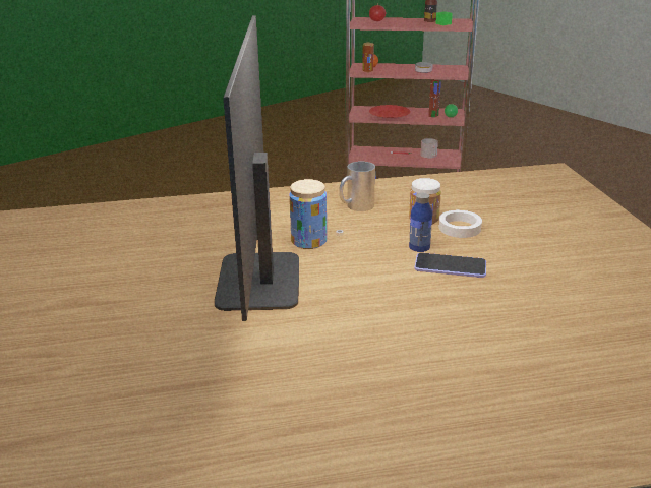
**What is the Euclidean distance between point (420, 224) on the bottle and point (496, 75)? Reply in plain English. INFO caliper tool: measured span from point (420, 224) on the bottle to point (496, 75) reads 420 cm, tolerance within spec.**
The answer is 420 cm.

